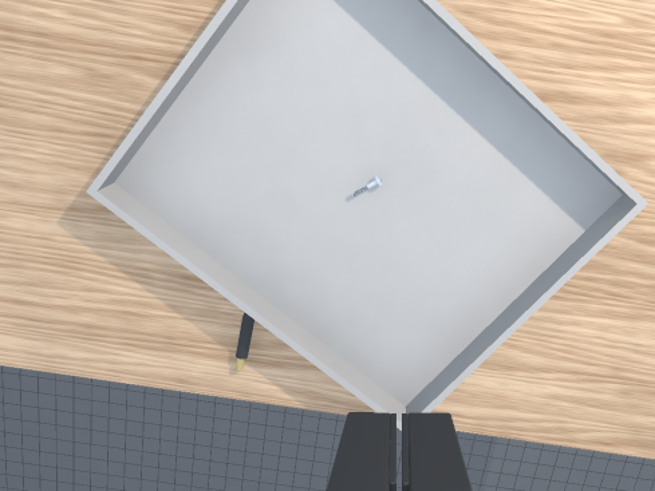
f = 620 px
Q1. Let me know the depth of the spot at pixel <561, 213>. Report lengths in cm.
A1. About 39.5 cm

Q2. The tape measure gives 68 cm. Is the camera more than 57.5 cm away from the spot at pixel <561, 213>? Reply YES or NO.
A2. YES

